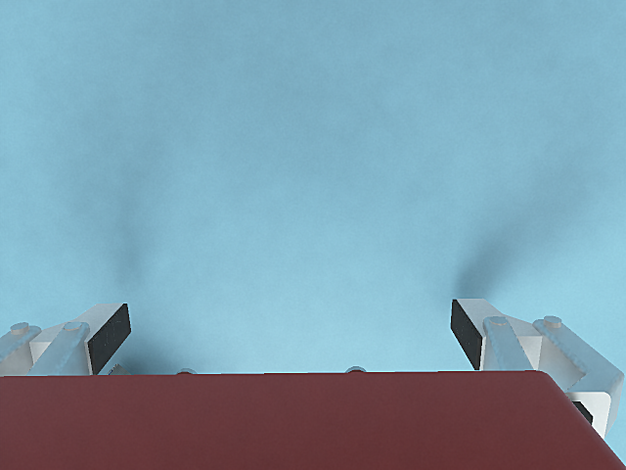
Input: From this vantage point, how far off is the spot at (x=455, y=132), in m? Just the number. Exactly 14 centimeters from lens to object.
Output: 0.14
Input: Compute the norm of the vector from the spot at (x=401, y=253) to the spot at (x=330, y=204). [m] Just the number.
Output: 0.028
